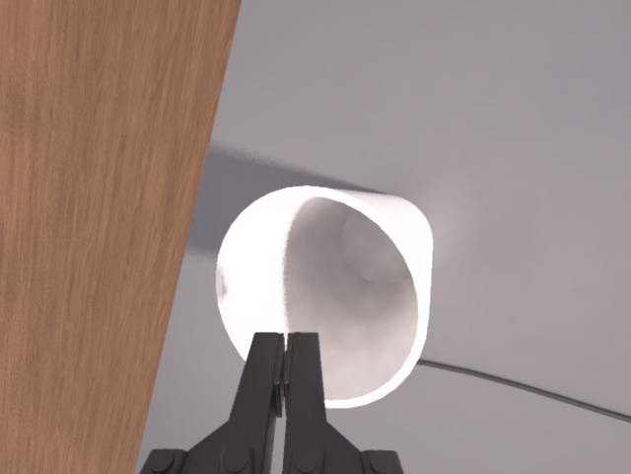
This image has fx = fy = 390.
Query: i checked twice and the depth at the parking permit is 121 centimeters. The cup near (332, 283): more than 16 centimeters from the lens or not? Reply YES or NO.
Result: YES
